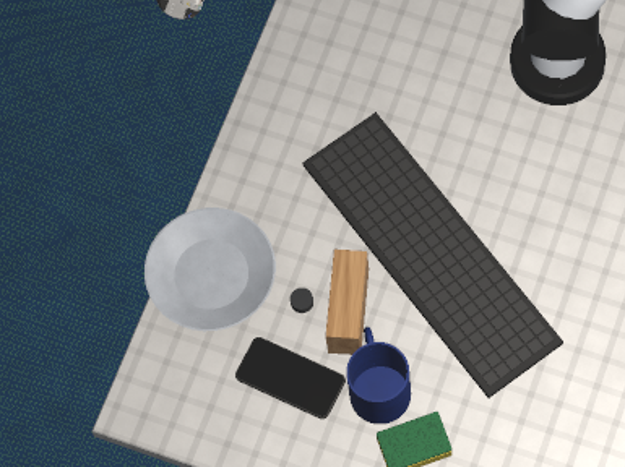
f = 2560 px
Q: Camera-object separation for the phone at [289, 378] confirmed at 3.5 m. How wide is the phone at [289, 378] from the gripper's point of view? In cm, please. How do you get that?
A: Depth ≈ 350.0 cm (as stated)
Edge pixels: (280, 400), (300, 356)
Span in pixels = √((300 - 280)² + (400 - 356)²) = 48 px
True span = depth · span in pixels / focal length = 350.0 · 48 / 2560 = 6.6 cm
